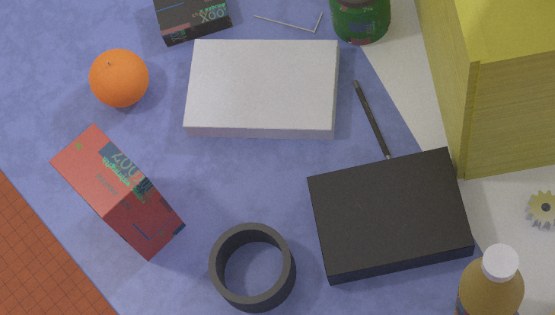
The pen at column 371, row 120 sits 1.04 m from the camera.
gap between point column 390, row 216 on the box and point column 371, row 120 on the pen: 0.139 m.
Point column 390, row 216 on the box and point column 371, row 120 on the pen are 0.139 m apart.
